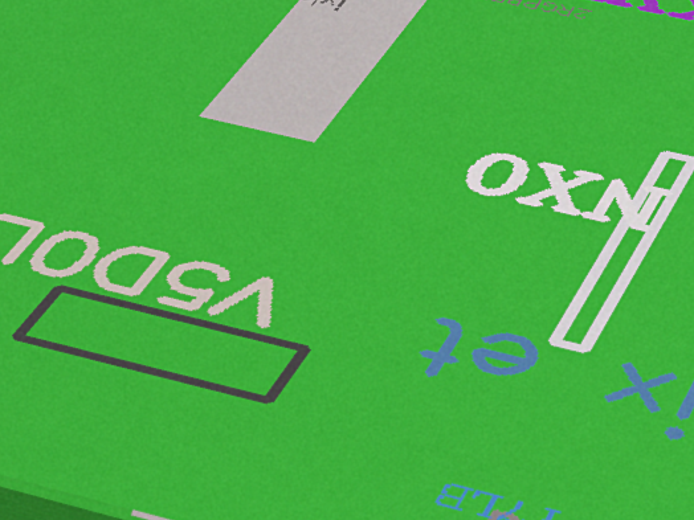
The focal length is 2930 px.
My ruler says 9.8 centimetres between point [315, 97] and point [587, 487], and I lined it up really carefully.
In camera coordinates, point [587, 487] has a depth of 35.8 centimetres.
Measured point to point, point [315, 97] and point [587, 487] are 9.8 centimetres apart.
